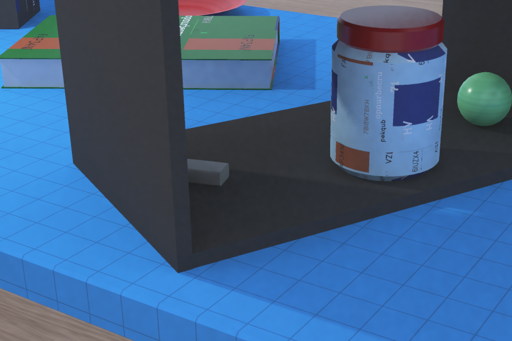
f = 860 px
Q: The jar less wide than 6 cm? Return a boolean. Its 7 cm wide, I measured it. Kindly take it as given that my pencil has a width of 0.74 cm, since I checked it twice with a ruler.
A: false
